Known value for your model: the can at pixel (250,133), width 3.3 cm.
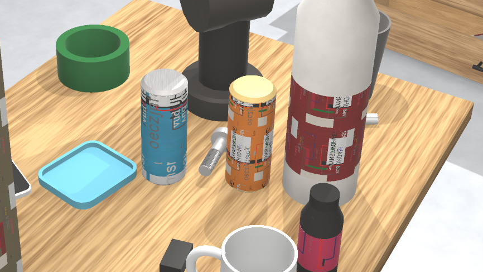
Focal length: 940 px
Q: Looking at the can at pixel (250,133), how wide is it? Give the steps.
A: Real size = 3.3 cm (given)
Answer: 3.3 cm
